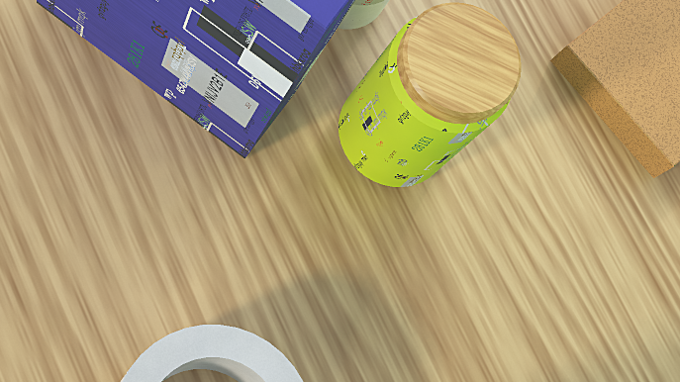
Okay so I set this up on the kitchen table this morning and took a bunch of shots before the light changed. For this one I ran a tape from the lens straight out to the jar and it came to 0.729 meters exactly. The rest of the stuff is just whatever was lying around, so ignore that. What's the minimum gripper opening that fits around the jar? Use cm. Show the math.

Depth = 72.9 cm (your figure)
Edge pixels: (387, 48), (469, 141)
Apparent size = sqrt((469 - 387)^2 + (141 - 48)^2) = 124 px
Focal length ≈ 1320 px
Actual size = depth * apparent size / focal length = 72.9 * 124 / 1320 = 6.8 cm
